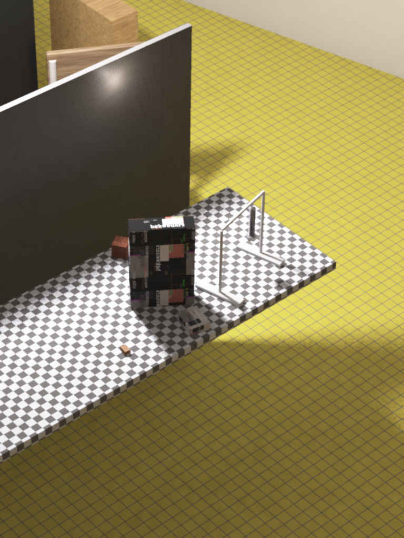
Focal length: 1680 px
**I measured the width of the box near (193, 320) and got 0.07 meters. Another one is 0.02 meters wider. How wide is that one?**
0.09 meters

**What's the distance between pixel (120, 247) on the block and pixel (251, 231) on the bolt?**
about 0.39 meters

